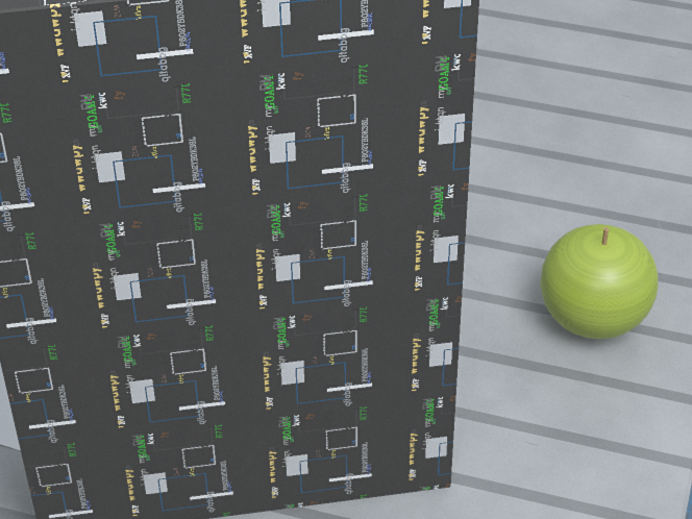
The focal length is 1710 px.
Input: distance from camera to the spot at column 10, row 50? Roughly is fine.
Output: 60 cm
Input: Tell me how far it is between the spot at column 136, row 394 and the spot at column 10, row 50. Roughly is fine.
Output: 19 cm
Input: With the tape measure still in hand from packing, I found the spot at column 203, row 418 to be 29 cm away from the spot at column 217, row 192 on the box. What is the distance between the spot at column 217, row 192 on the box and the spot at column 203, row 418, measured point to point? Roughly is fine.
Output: 29 cm
